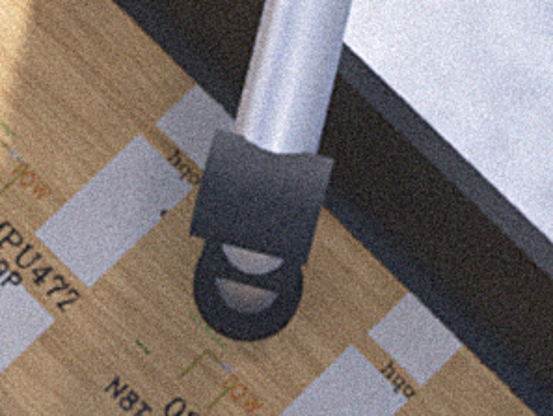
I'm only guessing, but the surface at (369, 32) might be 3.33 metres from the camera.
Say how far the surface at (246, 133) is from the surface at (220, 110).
Around 0.58 metres, point to point.
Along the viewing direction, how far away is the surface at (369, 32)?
Close to 2.93 metres.
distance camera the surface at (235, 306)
The camera is 2.01 metres from the surface at (235, 306).
